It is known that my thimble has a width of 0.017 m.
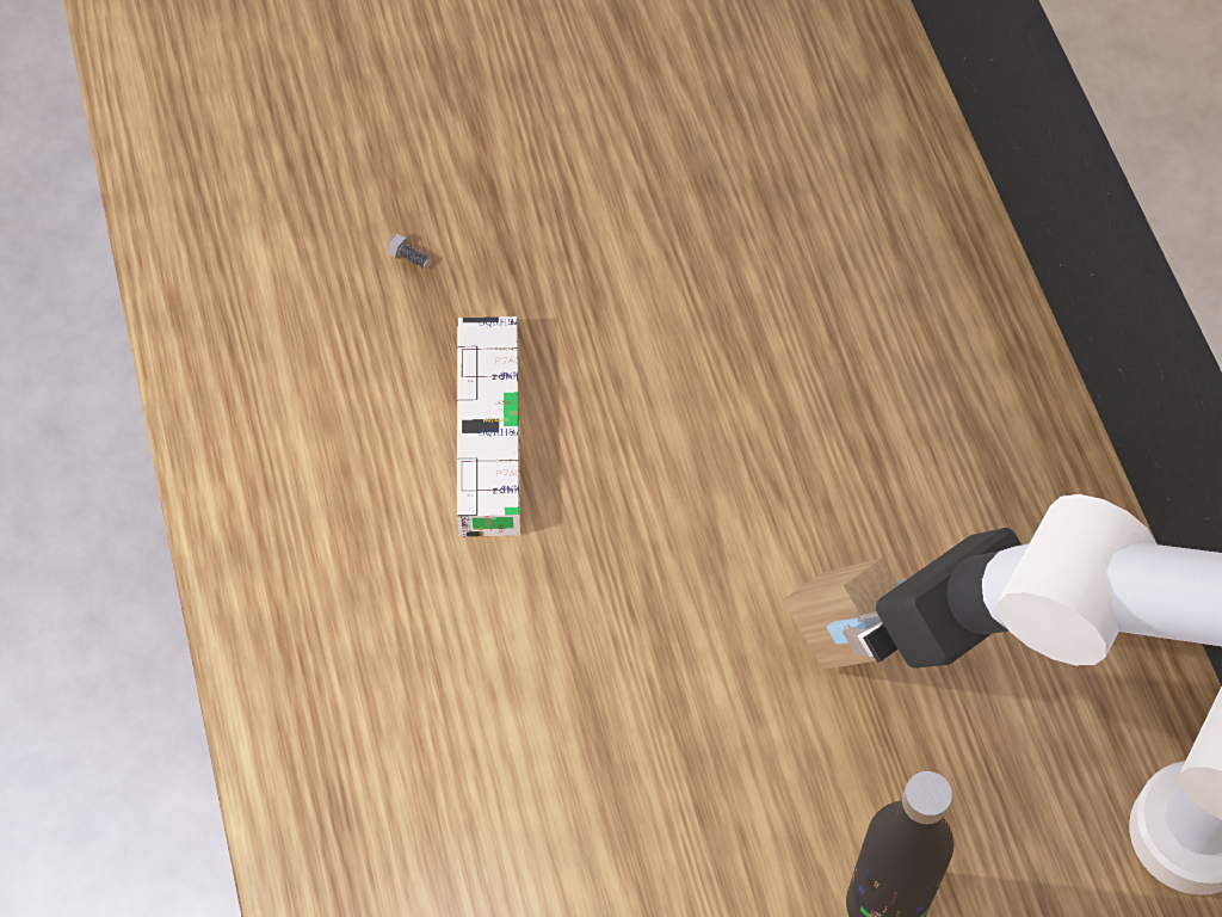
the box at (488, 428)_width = 0.05 m.
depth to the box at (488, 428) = 1.73 m.
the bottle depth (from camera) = 1.42 m.
